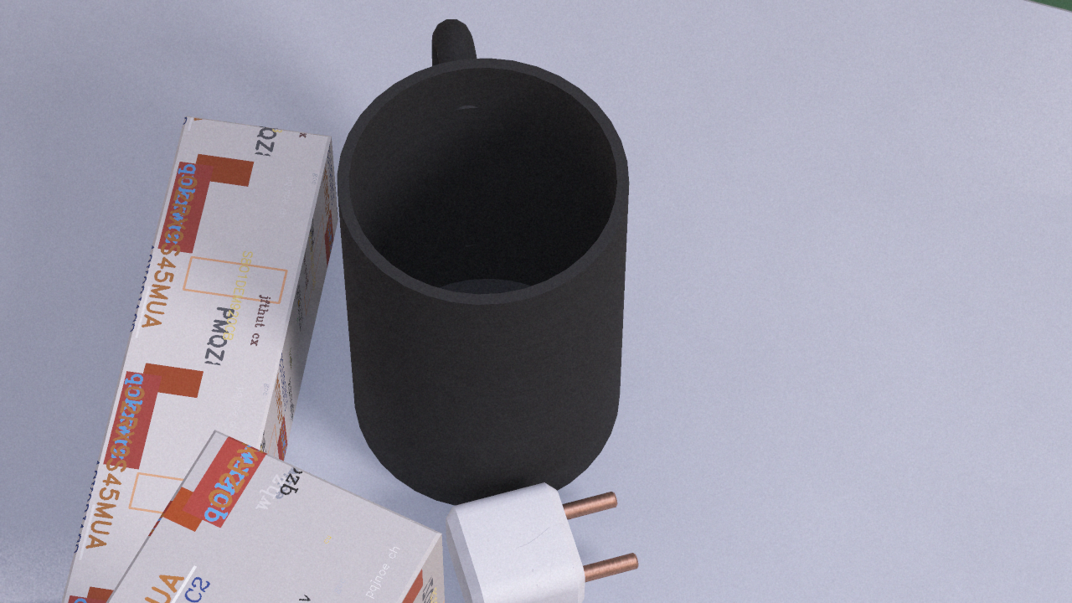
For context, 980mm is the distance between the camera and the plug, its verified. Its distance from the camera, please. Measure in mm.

You said it's 980mm.

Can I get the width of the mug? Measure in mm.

71mm wide.

